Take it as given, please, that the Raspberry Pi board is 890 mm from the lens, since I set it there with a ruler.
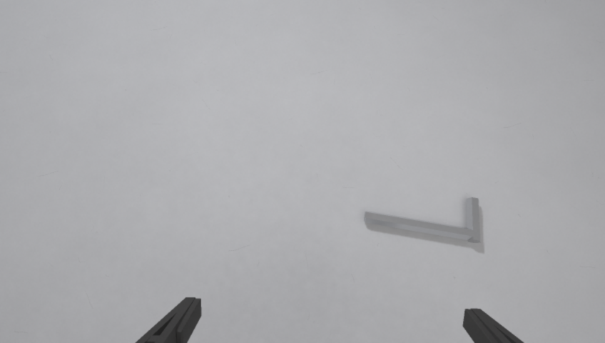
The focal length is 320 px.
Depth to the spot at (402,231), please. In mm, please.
244
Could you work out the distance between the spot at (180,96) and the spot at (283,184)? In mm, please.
134
